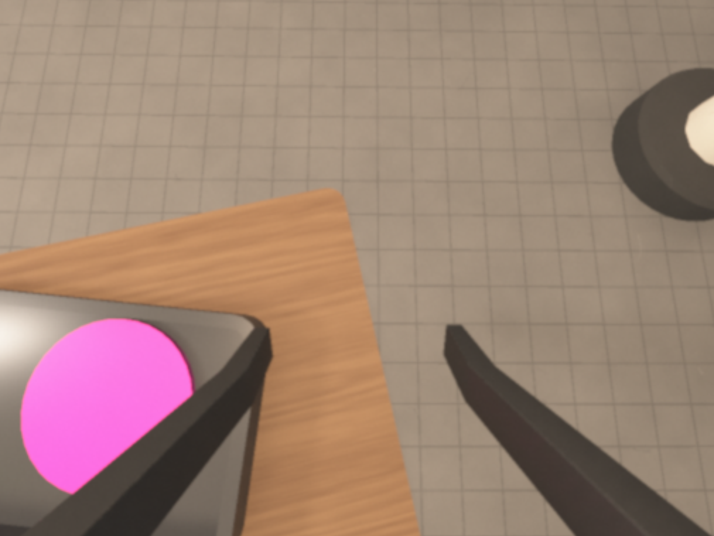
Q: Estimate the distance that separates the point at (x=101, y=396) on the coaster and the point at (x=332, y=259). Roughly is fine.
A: 14 centimetres.
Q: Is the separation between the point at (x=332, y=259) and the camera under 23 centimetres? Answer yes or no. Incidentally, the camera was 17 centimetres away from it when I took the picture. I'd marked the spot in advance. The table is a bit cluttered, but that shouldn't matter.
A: Yes.
